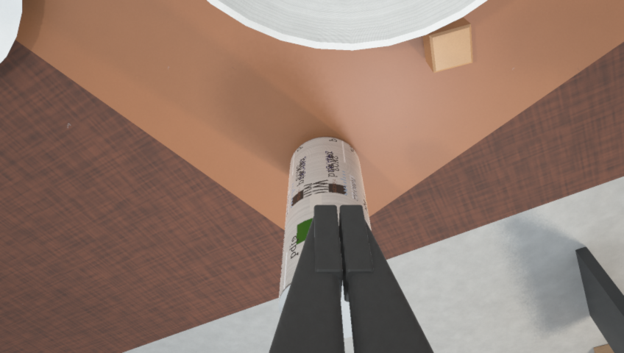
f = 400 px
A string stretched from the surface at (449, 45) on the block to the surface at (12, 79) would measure 0.284 m.
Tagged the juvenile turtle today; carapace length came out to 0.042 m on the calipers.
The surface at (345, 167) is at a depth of 0.261 m.
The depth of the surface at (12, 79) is 0.268 m.
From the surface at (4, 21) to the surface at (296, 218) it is 0.205 m.
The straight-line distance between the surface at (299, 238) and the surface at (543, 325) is 1.887 m.
